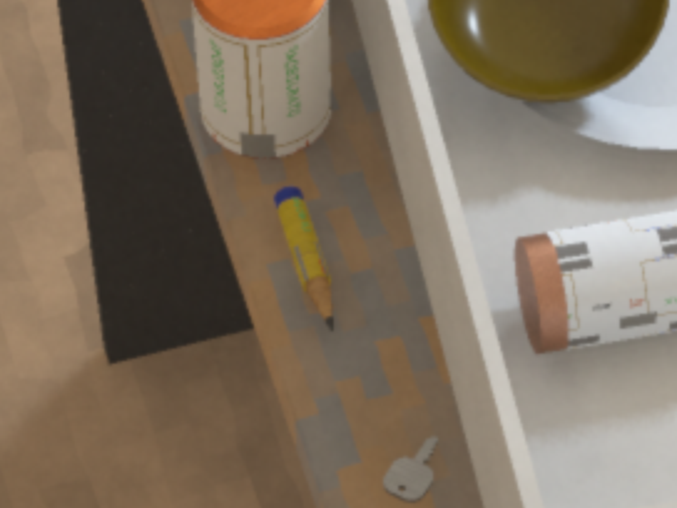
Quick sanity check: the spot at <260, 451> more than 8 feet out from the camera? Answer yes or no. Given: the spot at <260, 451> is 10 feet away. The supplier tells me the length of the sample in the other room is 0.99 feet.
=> yes
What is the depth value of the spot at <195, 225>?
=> around 9.8 feet
